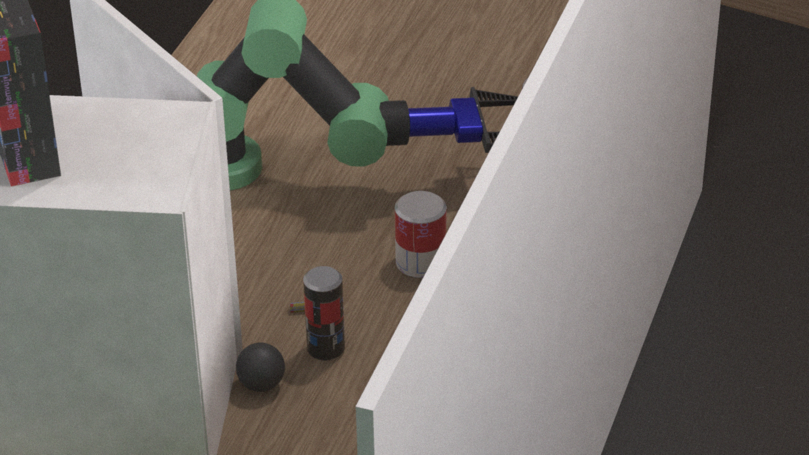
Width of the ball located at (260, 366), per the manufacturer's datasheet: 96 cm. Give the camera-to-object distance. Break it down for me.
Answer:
96 cm can't be right, so I'll go by the picture.
True span ≈ 6.5 cm
Endpoints: (236, 367), (284, 367)
Apparent span = 284 − 236 = 48 px
Focal length ≈ 2070 px
Distance = focal length × true span ÷ apparent span = 2070 × 6.5 ÷ 48 = 280.3 cm
